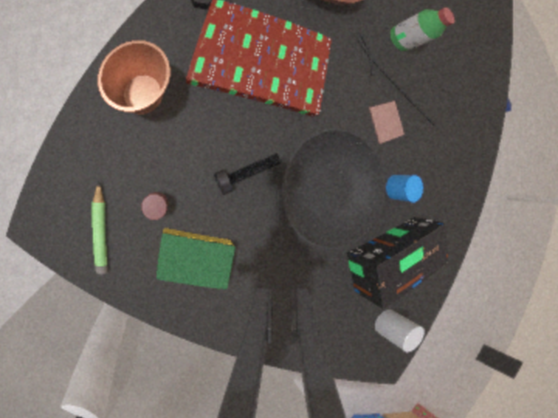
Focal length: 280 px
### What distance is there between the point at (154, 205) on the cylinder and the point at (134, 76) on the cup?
0.166 m.

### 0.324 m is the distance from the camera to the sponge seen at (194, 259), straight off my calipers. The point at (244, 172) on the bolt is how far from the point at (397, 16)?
0.444 m.

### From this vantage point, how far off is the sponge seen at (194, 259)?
0.324 m.

